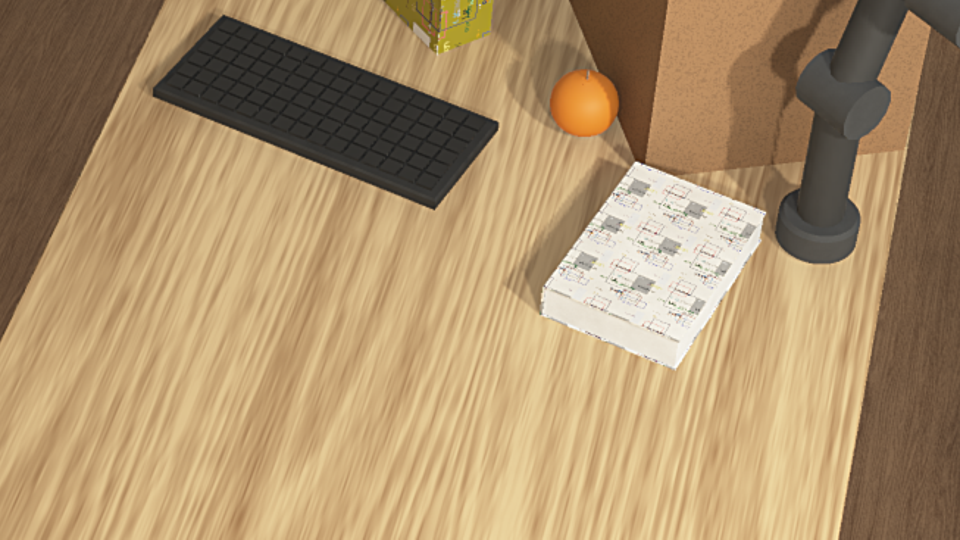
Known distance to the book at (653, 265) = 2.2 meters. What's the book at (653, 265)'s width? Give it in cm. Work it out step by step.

Distance from the camera ≈ 220.0 cm, as given
Opposite edges: (591, 222), (717, 306)
Apparent size = √((717 − 591)² + (306 − 222)²) = 151 px
Focal length ≈ 3140 px
Physical size = distance from the camera × apparent size ÷ focal length = 220.0 × 151 ÷ 3140 = 10.6 cm
